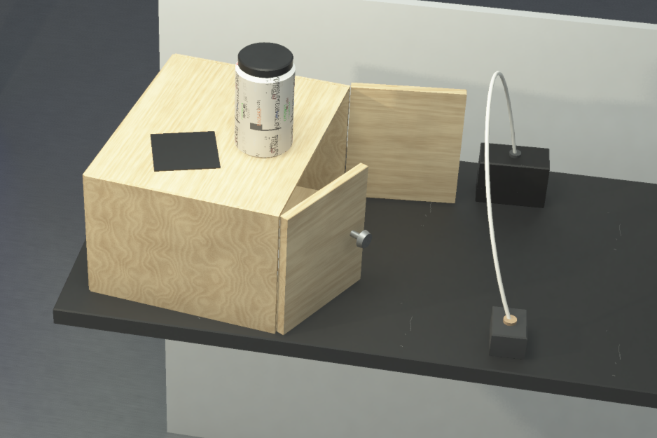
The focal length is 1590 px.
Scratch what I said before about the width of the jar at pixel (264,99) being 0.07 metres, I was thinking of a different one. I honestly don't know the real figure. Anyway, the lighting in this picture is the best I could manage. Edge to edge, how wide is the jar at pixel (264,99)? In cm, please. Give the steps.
Distance from the camera ≈ 227.3 cm
Opposite edges: (235, 99), (293, 101)
Span in pixels = √((293 − 235)² + (101 − 99)²) = 58 px
Actual span = distance from the camera × span in pixels / focal length = 227.3 × 58 / 1590 = 8.3 cm
